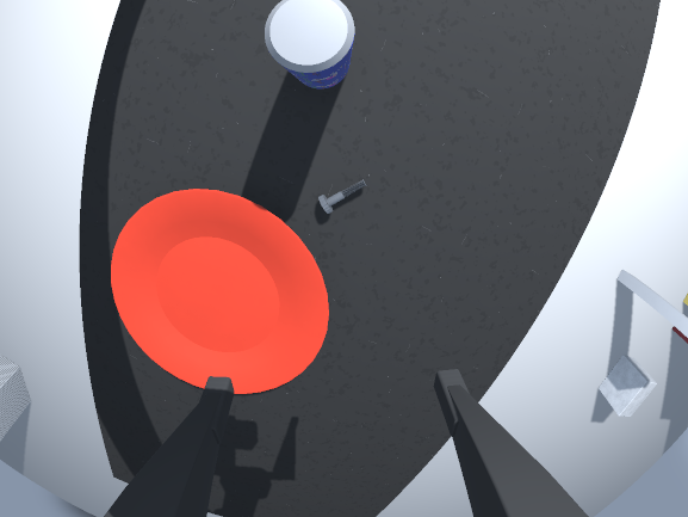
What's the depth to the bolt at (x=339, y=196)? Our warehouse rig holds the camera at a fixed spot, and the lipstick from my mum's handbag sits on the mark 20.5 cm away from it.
Around 33.2 cm.
